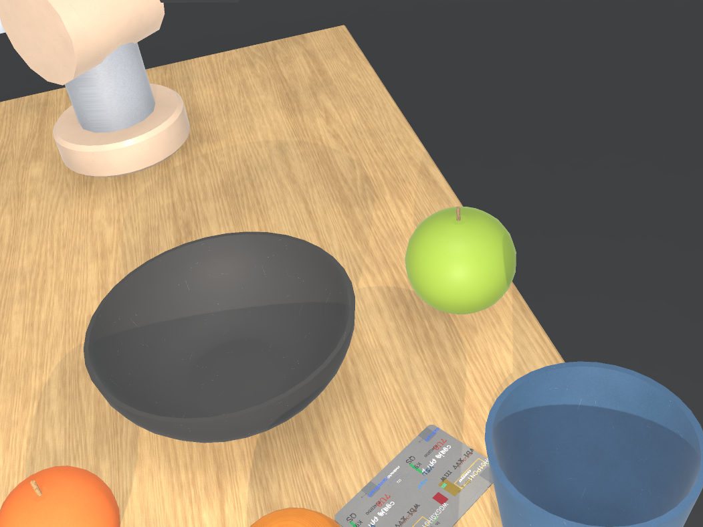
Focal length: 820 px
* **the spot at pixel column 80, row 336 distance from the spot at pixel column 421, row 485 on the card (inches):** 11.1
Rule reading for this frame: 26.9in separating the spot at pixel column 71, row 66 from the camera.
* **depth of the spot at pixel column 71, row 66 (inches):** 26.9
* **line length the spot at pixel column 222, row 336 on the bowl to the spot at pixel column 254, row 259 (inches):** 2.3
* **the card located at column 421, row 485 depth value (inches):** 18.1
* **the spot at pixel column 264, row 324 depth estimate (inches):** 22.4
